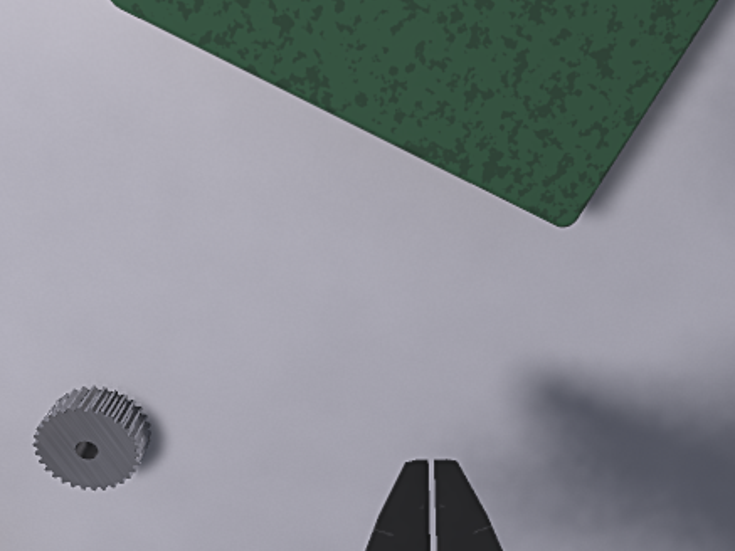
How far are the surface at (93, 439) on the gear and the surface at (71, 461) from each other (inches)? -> 0.4
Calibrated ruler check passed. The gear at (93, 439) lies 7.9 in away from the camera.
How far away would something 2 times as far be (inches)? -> 15.8
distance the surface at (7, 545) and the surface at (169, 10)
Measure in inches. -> 7
